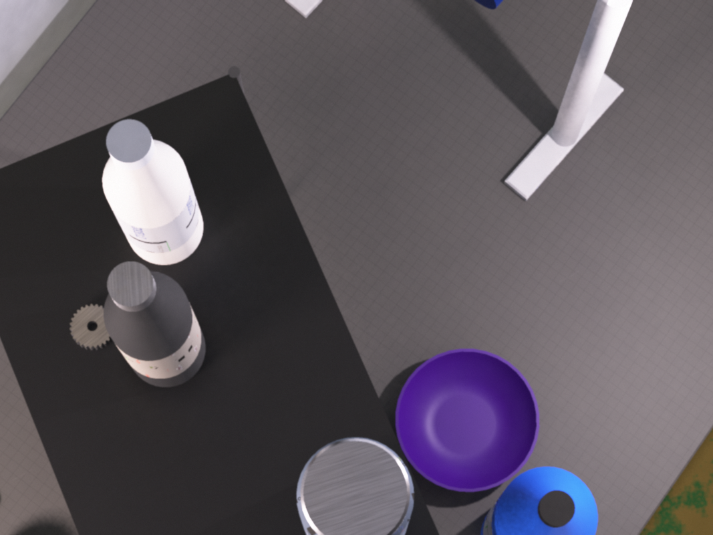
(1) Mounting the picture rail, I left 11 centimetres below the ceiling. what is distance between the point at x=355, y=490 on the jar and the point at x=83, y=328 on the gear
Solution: 29 centimetres
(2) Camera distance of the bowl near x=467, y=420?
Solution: 185 centimetres
